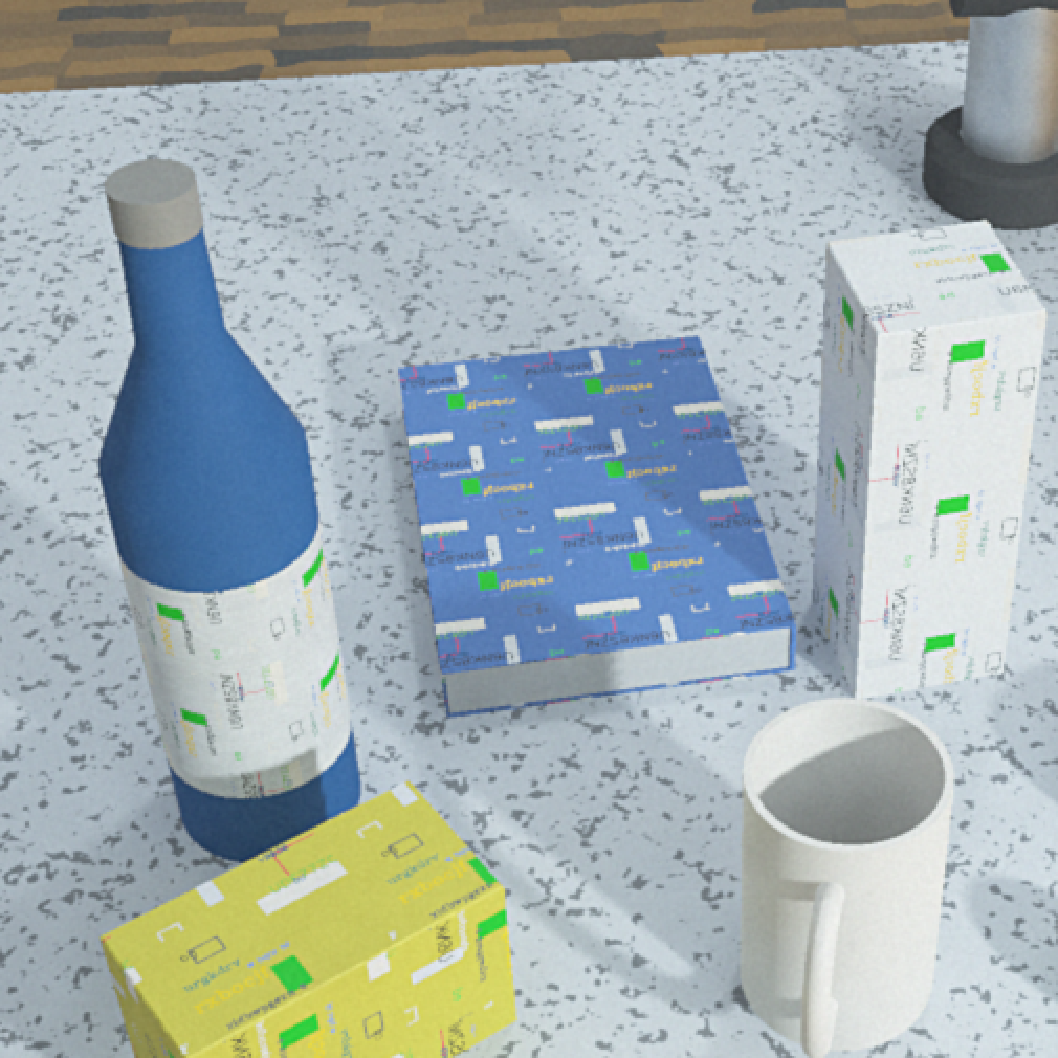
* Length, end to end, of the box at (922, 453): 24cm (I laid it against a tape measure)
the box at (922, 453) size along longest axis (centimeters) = 24
